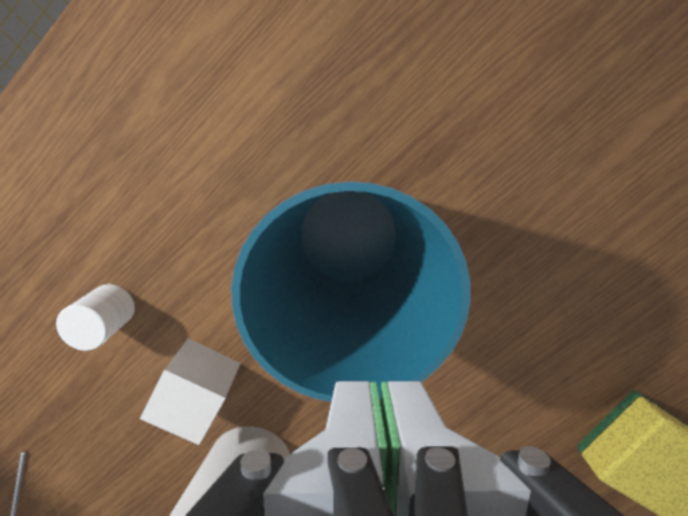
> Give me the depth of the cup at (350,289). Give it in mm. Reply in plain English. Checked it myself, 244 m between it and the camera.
About 244 mm, going by the photo. Is 244 m a typo?
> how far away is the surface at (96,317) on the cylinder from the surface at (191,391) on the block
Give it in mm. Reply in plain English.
66 mm
